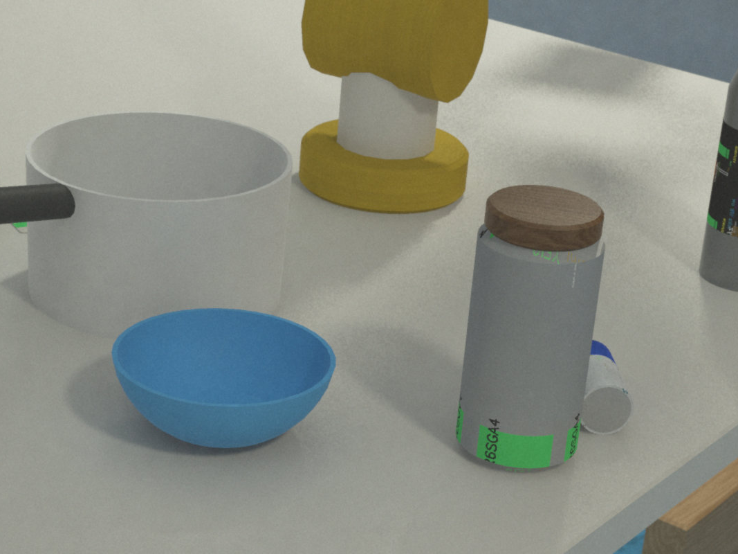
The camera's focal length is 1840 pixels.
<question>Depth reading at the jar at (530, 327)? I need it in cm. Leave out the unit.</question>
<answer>98.6</answer>
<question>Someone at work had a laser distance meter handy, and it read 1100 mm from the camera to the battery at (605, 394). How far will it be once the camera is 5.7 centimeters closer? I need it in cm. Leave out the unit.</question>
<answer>104.3</answer>
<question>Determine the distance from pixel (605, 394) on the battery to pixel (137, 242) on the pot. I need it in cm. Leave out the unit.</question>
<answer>30.4</answer>
